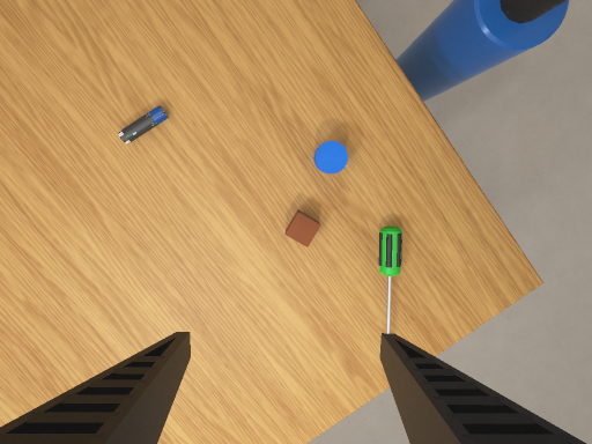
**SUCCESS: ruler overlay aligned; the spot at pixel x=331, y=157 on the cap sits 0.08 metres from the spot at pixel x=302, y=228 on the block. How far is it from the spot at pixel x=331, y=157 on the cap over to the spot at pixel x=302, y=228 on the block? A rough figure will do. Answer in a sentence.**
Between the spot at pixel x=331, y=157 on the cap and the spot at pixel x=302, y=228 on the block, the distance is 0.08 metres.

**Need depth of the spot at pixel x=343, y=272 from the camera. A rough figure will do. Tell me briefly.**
The spot at pixel x=343, y=272 sits 0.43 metres from the camera.

